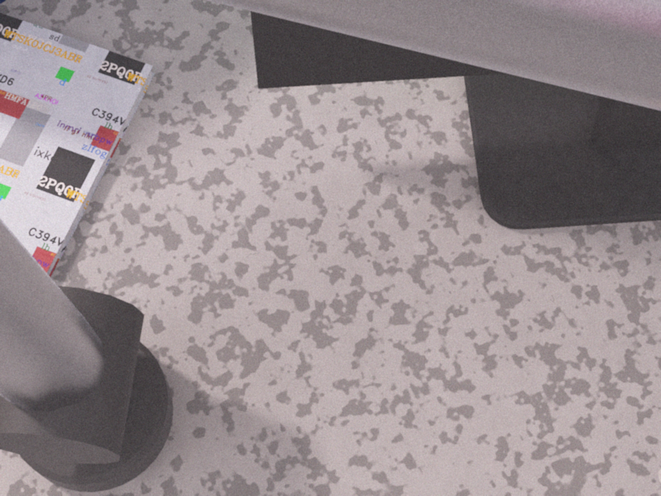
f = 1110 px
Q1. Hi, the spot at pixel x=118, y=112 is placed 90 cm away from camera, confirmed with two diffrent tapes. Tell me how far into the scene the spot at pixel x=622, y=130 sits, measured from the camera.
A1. about 86.7 cm

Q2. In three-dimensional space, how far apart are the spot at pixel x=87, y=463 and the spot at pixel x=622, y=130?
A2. about 47.3 cm

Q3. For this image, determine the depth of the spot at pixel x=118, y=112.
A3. 90 cm

